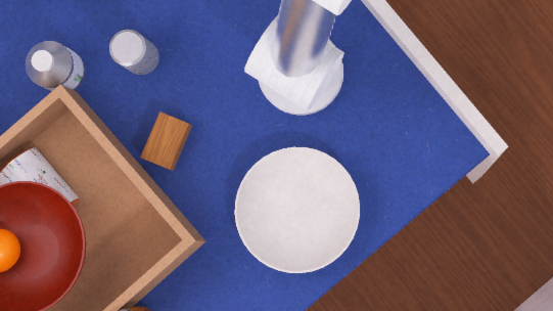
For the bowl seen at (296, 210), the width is 18 centimetres.
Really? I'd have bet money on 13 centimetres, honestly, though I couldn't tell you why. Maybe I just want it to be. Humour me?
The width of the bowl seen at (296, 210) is 18 centimetres.
